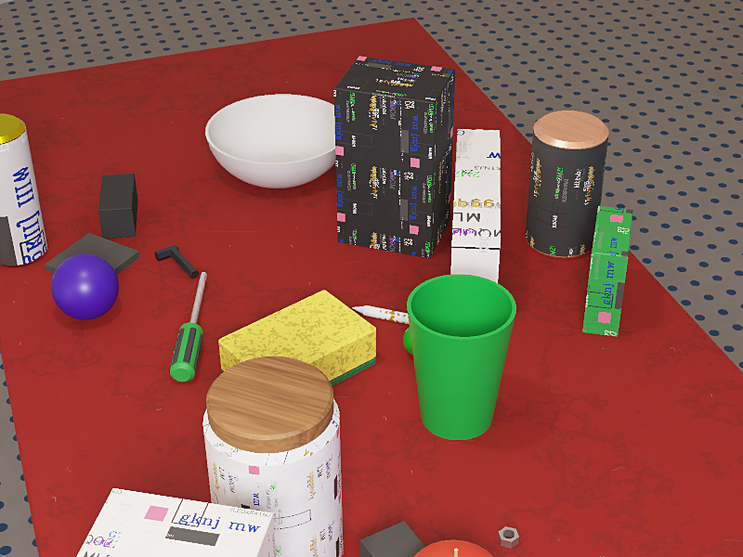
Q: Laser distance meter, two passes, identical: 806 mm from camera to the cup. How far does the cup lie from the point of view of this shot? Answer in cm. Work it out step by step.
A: Distance = 80.6 cm (as stated)
Answer: 80.6 cm
